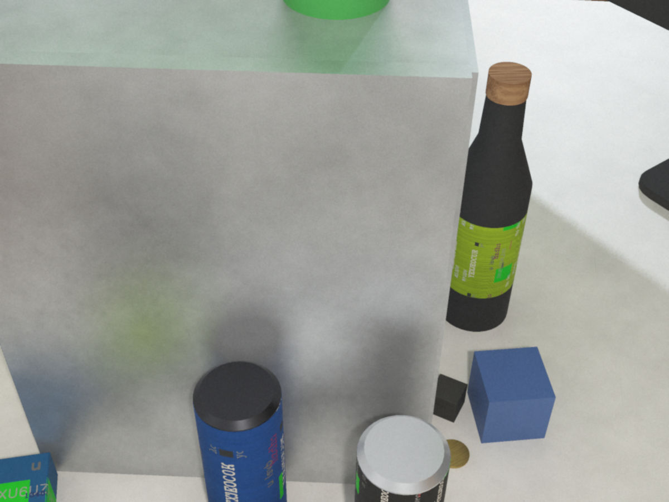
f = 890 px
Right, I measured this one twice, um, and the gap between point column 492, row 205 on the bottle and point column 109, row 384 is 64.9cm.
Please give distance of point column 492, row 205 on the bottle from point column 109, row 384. 64.9cm
